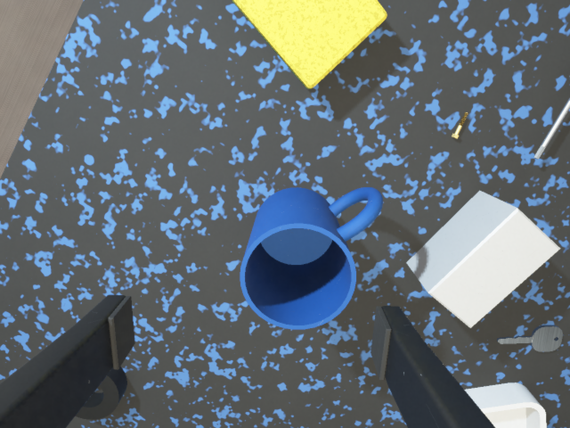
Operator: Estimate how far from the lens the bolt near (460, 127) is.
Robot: 300 mm.
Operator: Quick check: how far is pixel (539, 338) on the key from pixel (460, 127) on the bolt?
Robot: 215 mm.
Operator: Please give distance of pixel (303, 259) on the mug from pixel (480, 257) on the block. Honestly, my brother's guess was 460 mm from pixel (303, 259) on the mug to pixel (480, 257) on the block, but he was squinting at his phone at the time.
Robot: 138 mm.
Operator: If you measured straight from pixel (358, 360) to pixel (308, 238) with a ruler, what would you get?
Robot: 136 mm.
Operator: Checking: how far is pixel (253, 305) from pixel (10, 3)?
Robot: 656 mm.
